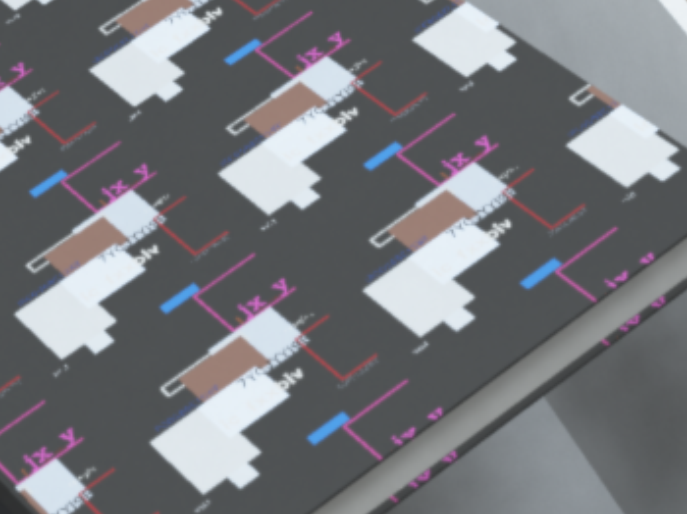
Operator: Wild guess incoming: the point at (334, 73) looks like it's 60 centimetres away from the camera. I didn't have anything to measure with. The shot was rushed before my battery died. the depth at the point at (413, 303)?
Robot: Approximately 62.1 centimetres.
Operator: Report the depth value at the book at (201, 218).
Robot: 65.6 centimetres.
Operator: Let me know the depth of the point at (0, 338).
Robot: Close to 64.5 centimetres.
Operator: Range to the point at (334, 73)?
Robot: The camera is 68 centimetres from the point at (334, 73).
